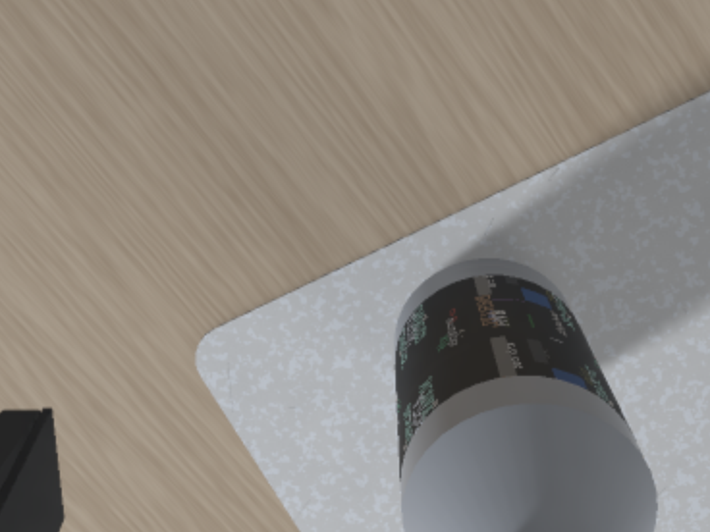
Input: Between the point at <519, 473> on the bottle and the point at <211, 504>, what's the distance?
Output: 6.8 inches.
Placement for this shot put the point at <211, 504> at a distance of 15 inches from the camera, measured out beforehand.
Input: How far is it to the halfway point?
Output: 7.5 inches.
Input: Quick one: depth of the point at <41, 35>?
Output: 12.3 inches.
